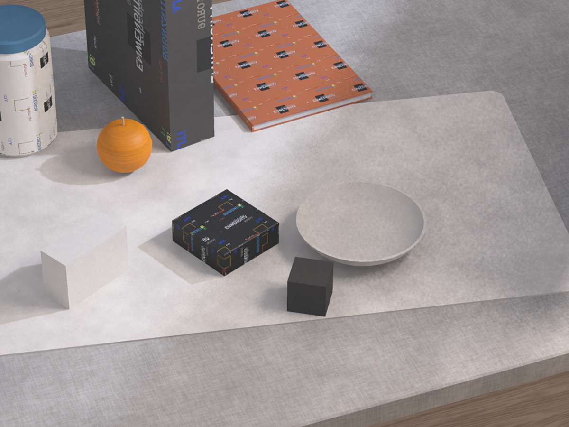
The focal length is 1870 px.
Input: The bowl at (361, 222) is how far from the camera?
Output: 196 centimeters
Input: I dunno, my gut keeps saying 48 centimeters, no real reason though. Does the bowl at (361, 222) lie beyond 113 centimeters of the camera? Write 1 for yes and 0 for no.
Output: 1
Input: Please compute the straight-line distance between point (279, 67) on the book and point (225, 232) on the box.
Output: 34 centimeters
